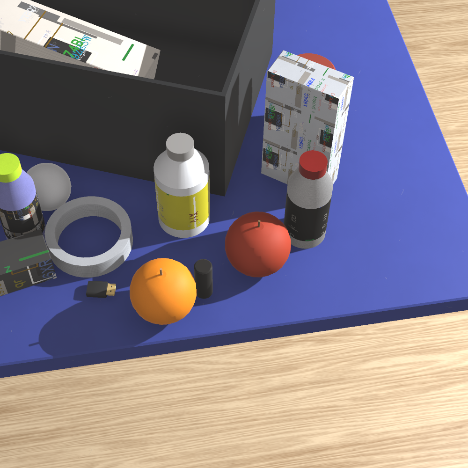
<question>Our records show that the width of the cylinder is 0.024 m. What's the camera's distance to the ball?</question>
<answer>1.261 m from the camera.</answer>
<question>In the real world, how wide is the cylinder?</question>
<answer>0.024 m wide.</answer>
